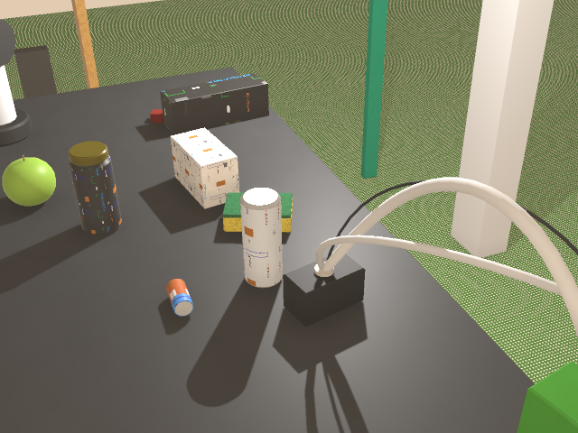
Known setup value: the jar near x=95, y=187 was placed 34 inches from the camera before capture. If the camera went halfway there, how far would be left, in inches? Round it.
17 inches.
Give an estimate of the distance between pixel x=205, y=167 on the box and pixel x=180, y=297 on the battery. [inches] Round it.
Approx. 9 inches.
